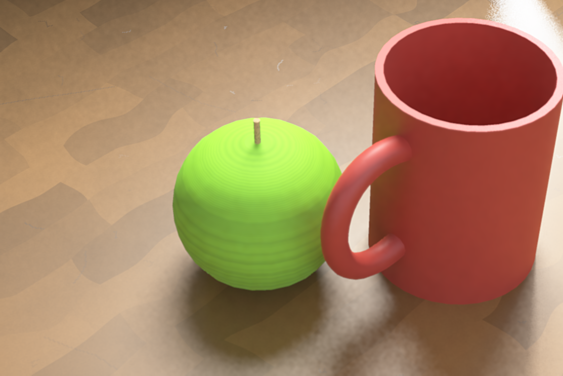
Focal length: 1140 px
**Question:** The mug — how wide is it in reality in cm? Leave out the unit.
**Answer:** 6.7

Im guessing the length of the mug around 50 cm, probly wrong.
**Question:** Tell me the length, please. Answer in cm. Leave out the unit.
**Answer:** 10.8

